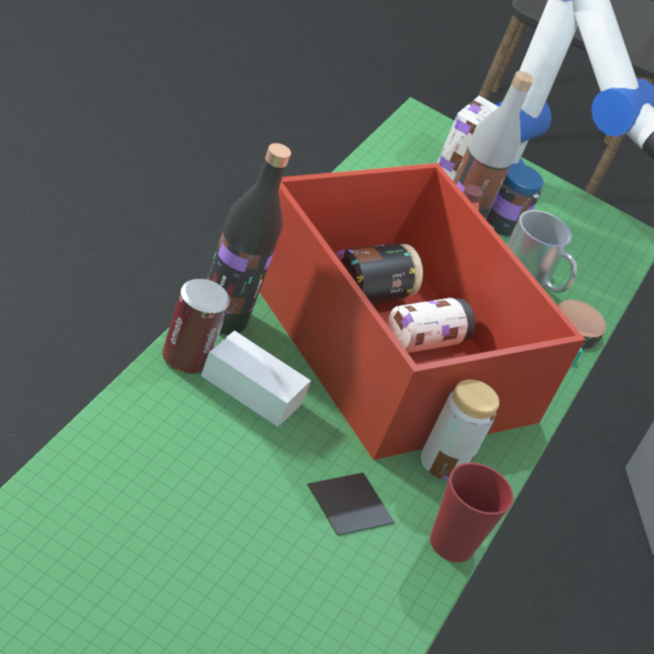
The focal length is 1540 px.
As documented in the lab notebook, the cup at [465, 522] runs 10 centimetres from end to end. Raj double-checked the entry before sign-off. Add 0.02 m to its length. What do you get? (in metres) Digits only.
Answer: 0.12
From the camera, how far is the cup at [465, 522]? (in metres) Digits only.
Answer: 1.5
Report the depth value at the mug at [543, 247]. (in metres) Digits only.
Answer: 1.87
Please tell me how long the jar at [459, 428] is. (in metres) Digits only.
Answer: 0.11
